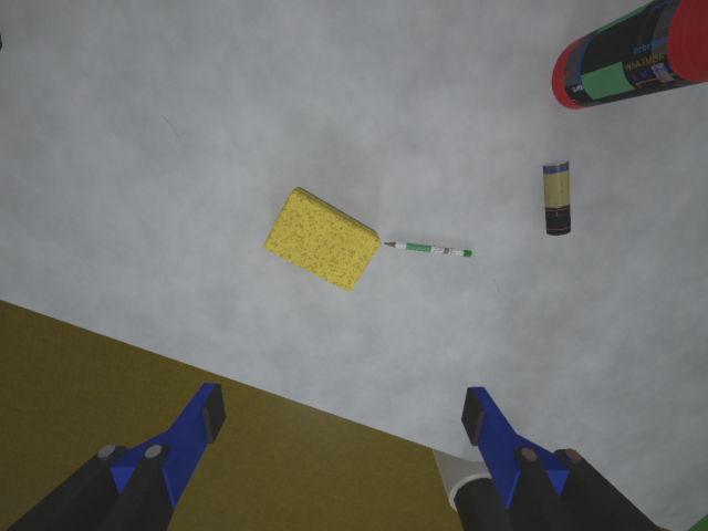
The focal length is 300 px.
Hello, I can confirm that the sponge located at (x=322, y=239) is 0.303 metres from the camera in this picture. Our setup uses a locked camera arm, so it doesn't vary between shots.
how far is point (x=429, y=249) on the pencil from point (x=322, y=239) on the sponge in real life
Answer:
0.132 metres
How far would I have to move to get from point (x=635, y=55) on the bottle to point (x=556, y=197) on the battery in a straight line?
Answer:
0.132 metres
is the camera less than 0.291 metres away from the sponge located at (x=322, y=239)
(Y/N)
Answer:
N
